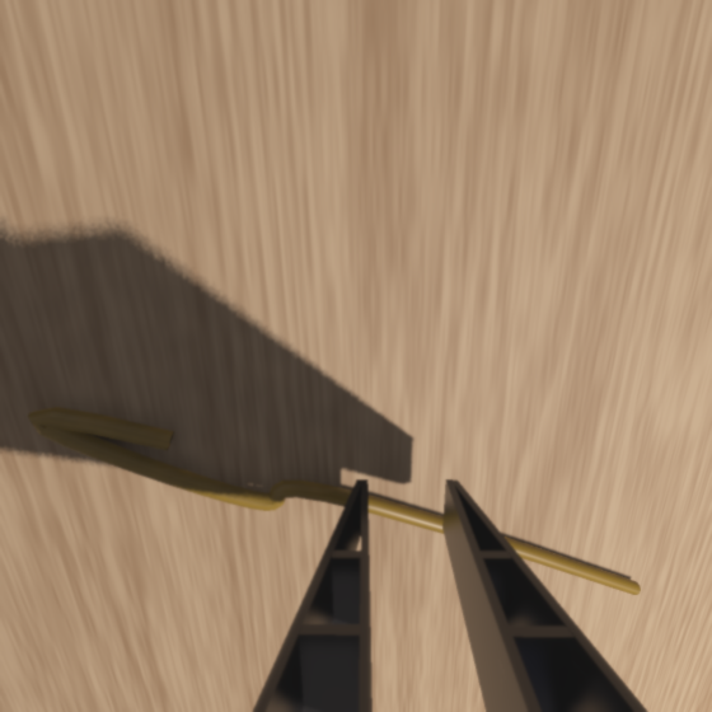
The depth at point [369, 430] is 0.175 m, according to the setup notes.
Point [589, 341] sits 0.179 m from the camera.
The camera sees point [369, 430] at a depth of 0.175 m.
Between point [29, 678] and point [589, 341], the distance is 0.295 m.
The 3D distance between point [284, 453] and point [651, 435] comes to 0.178 m.
